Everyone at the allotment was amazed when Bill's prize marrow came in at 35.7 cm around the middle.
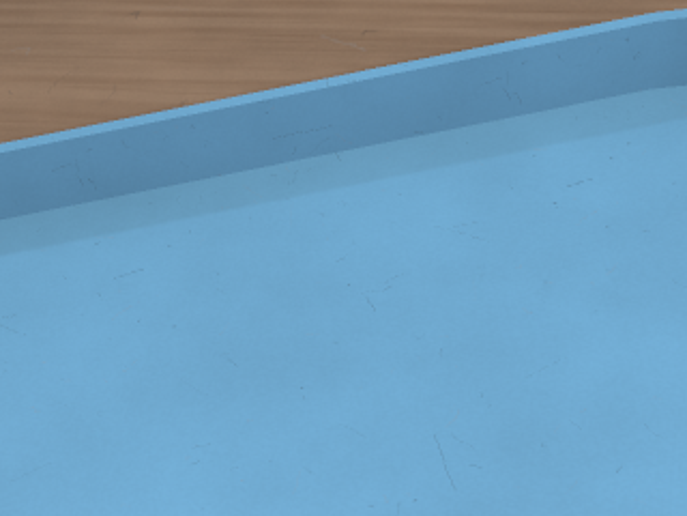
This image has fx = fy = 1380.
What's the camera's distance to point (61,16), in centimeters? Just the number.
36.3
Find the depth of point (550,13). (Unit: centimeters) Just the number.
34.3
